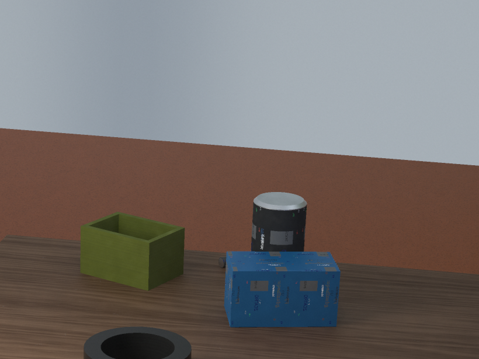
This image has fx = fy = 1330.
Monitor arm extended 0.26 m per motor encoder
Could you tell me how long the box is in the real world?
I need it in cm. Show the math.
Depth ~ 156.4 cm
Endpoints: (225, 289), (339, 289)
Apparent span = 339 - 225 = 114 px
True span = depth * apparent span / focal length = 156.4 * 114 / 1330 = 13.4 cm
